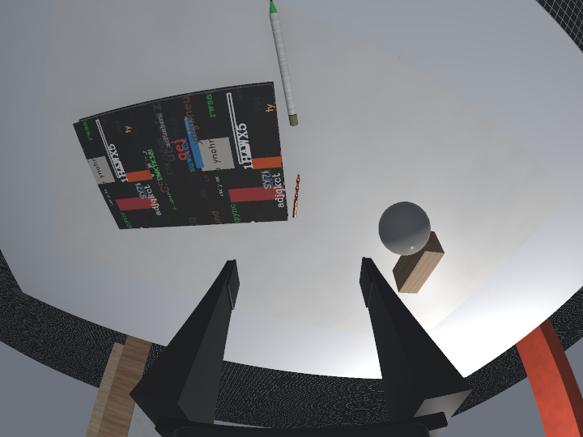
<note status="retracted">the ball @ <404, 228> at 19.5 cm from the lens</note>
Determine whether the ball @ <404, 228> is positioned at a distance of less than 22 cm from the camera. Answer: no
